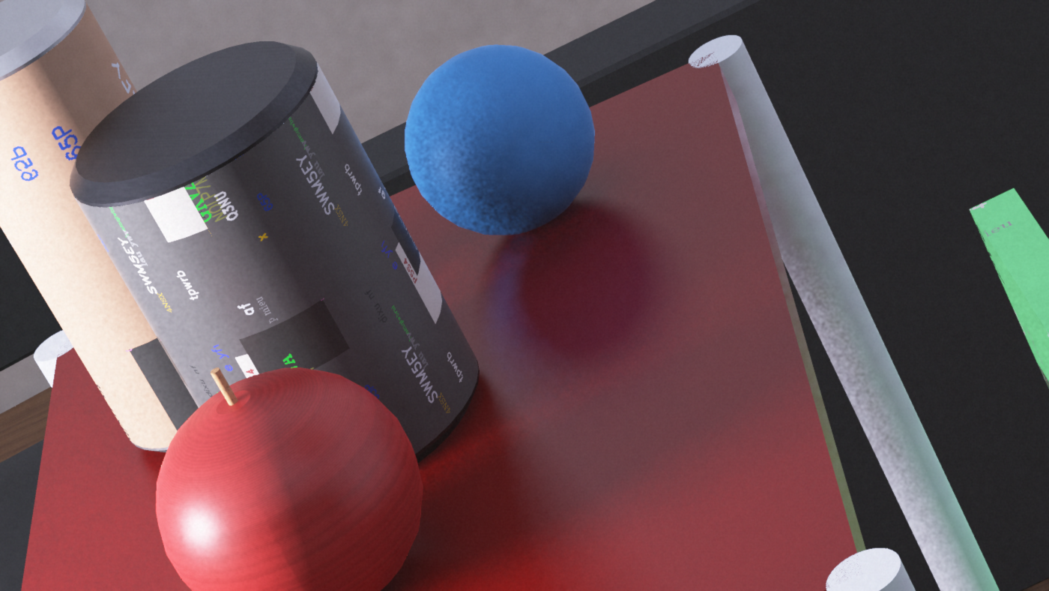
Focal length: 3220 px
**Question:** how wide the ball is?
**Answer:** 56 mm

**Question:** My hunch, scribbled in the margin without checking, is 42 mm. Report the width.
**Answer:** 56 mm

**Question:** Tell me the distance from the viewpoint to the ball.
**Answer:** 933 mm

